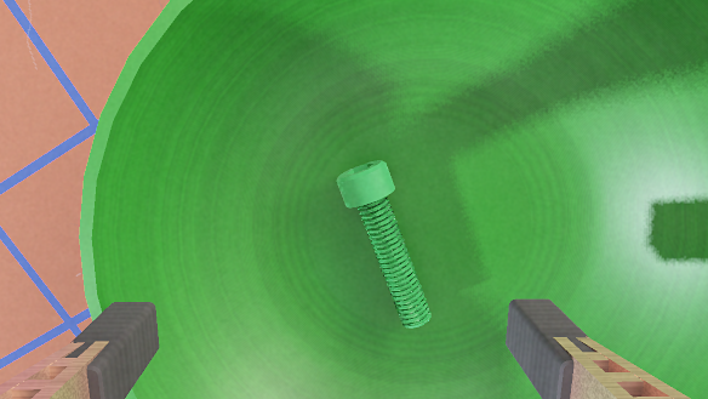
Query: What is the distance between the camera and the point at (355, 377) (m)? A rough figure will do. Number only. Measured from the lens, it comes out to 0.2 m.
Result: 0.2
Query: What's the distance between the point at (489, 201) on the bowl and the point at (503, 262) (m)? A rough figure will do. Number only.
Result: 0.03
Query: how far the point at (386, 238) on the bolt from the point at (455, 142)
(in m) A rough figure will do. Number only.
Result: 0.05
